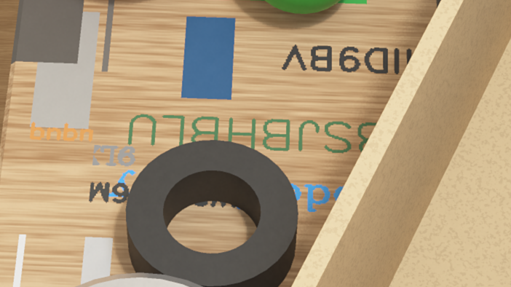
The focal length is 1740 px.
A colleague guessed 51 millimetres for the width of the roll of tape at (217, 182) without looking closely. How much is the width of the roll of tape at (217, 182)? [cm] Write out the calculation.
Depth: about 56.6 cm
Edges: (131, 187), (295, 247)
Span in pixels = sqrt((295 - 131)^2 + (247 - 187)^2) = 175 px
Physical span = depth * span in pixels / focal length = 56.6 * 175 / 1740 = 5.7 cm
